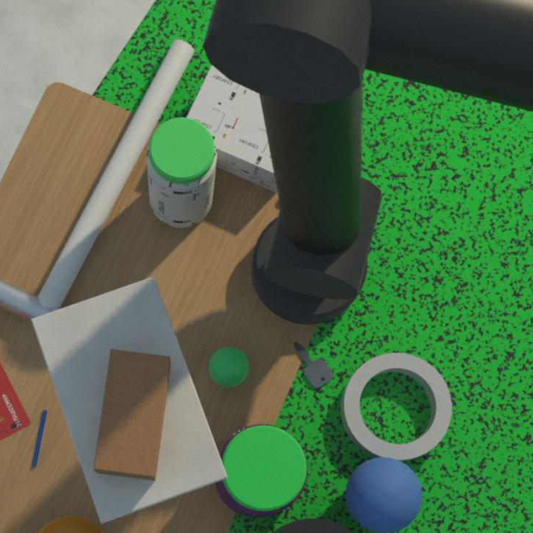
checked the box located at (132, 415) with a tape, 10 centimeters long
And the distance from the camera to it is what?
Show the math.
Actual size = 10.0 cm (from the question)
Opposite edges: (124, 476), (140, 353)
Size in the image = sqrt((140 - 124)^2 + (476 - 353)^2) = 124 px
Focal length ≈ 1120 px
Depth = focal length * actual size / size in the image = 1120 * 10.0 / 124 = 90.3 cm
